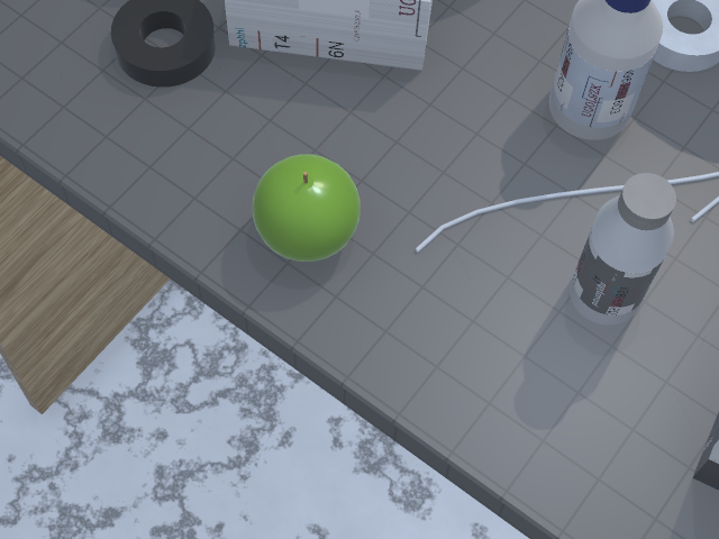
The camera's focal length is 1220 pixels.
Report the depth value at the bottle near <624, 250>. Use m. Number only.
0.702
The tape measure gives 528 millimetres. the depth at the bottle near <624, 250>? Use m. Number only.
0.528
